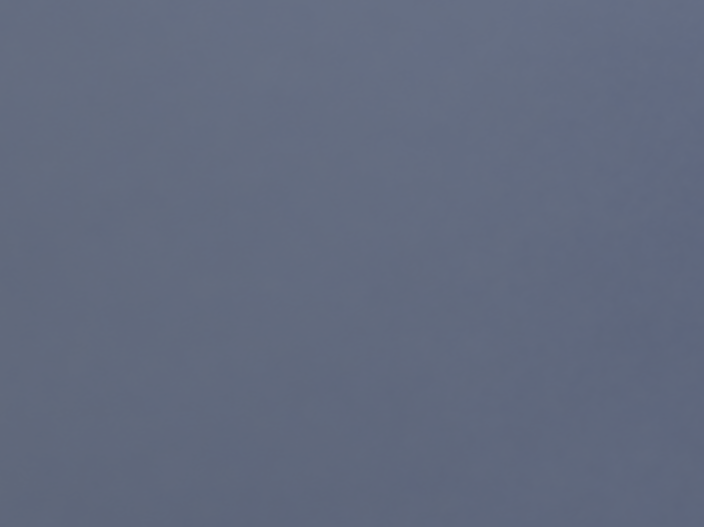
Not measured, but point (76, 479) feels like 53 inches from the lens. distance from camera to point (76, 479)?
Its depth is about 20.9 inches.
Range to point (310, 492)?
It's 21.5 inches away.
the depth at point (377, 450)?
Roughly 21.3 inches from the viewpoint.
